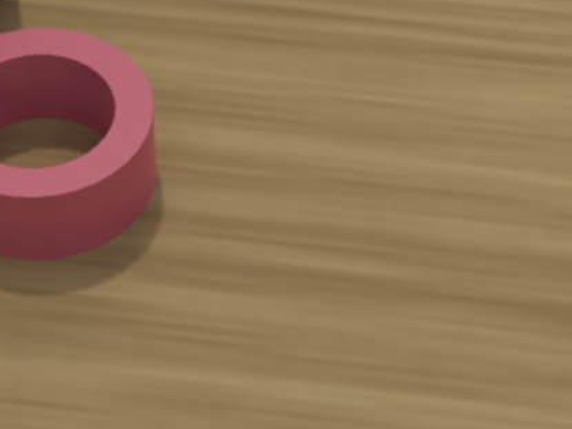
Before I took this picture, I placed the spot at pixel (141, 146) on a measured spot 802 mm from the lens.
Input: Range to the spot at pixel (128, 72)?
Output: The depth is 819 mm.
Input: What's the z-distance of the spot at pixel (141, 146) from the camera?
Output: Using the given value, 802 mm.
